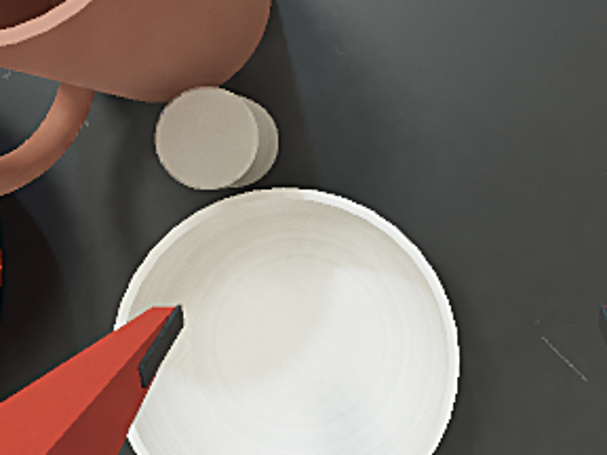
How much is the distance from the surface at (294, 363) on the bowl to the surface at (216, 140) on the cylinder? 8.1 centimetres
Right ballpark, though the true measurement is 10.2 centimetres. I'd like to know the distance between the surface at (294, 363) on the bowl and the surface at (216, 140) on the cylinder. 10.2 centimetres
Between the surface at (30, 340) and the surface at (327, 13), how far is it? 19 centimetres
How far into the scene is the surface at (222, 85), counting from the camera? 30.7 centimetres
